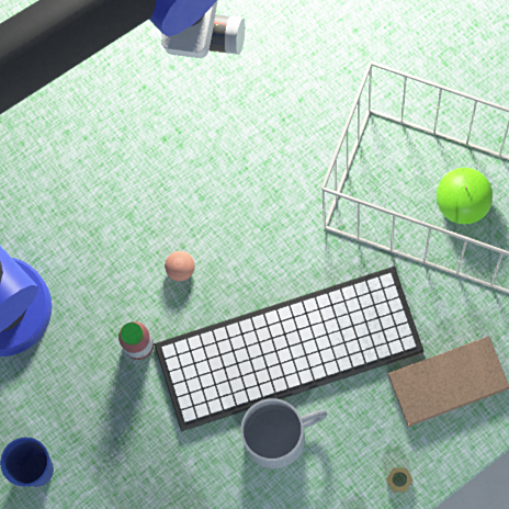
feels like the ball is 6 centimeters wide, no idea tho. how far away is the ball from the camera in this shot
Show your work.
Physical span ≈ 4.2 cm
Edges: (165, 266), (194, 266)
Span in pixels = 194 - 165 = 29 px
Focal length ≈ 1780 px
Distance from the camera = focal length × physical span / span in pixels = 1780 × 4.2 / 29 = 257.8 cm
